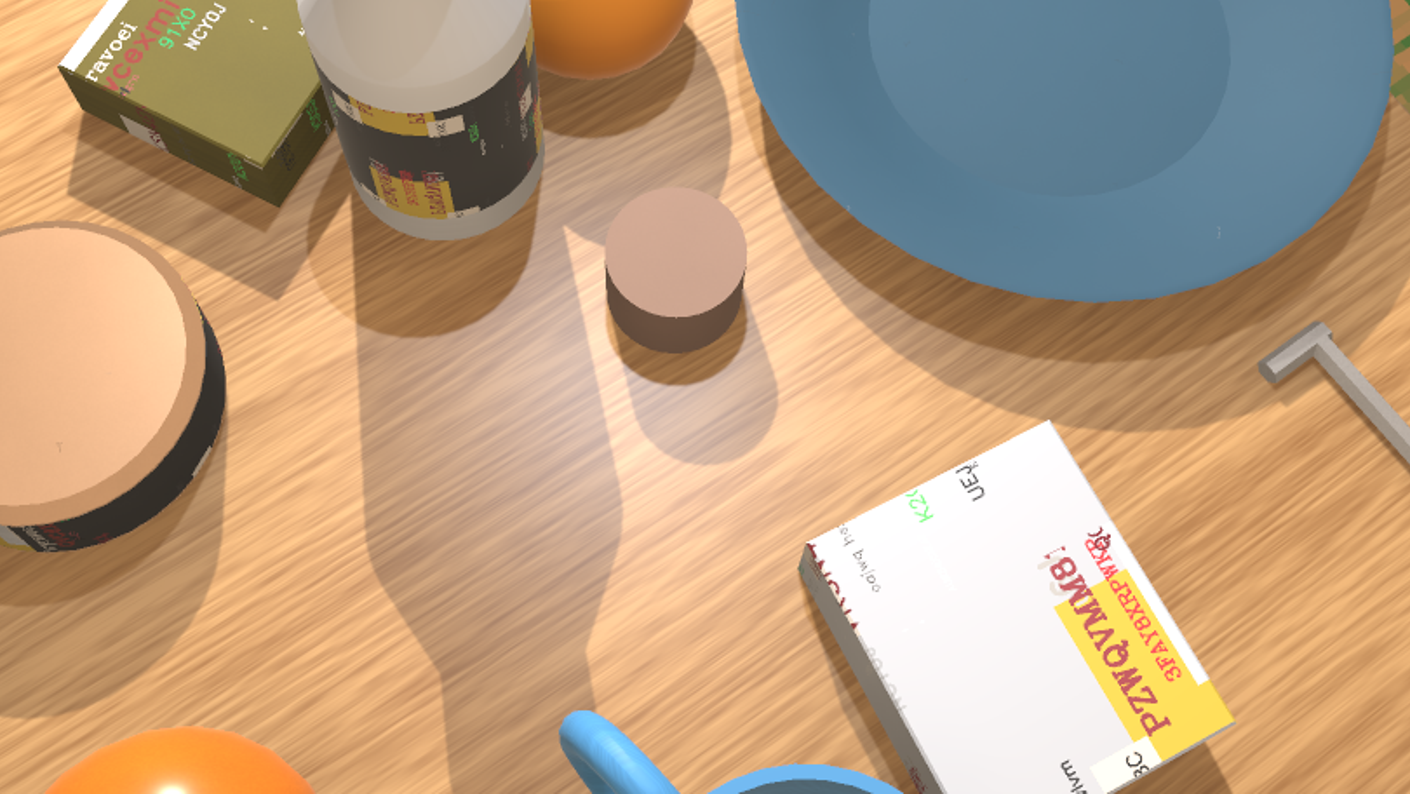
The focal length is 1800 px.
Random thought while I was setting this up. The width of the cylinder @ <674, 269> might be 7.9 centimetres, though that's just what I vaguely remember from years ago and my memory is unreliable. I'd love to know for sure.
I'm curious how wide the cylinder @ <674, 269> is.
3.8 centimetres

